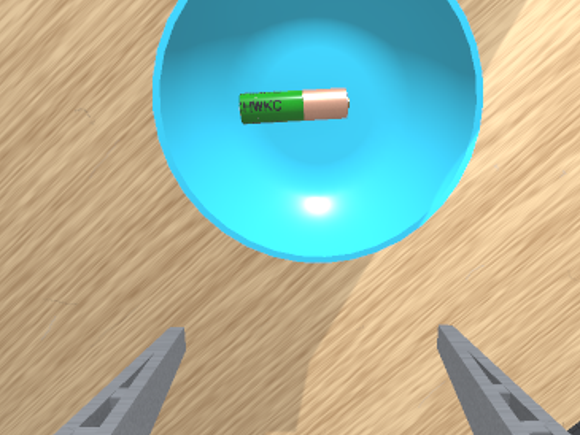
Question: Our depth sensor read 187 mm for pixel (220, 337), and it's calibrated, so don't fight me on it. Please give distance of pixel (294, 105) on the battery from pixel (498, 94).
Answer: 79 mm

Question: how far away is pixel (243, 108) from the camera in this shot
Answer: 151 mm

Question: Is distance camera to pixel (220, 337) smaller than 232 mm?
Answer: yes

